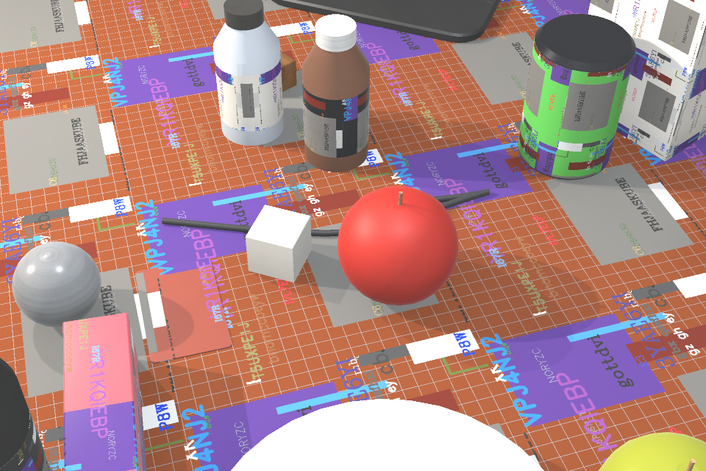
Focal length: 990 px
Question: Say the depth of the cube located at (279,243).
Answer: 0.677 m.

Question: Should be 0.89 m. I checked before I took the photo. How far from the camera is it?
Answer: 0.89 m.

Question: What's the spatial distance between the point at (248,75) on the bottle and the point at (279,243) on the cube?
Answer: 0.205 m.

